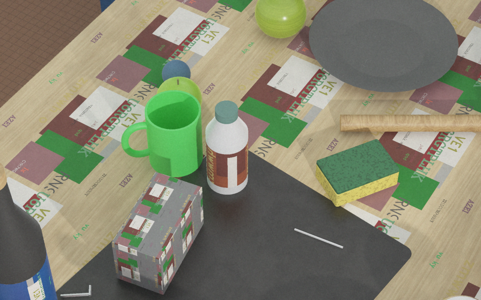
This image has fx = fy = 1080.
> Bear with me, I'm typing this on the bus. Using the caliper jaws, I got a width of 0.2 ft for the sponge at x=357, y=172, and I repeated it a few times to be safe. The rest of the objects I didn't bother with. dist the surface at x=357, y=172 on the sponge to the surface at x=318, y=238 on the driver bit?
~0.3 ft
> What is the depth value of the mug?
~4.1 ft
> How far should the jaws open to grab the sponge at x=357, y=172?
0.2 ft
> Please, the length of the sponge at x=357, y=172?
~0.3 ft
